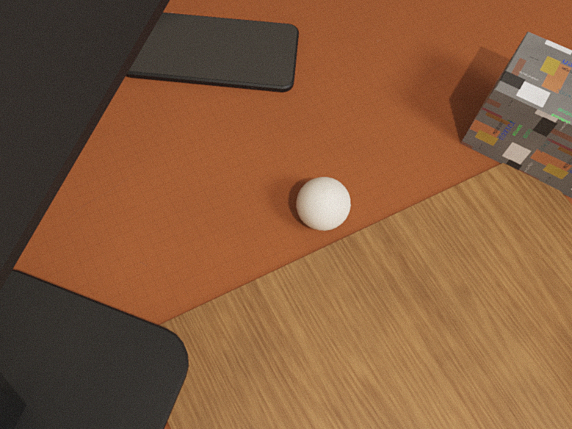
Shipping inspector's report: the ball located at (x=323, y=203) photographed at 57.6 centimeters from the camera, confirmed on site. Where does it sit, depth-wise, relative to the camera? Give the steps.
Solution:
Depth: about 57.6 cm (given)
So the depth is 57.6 cm.
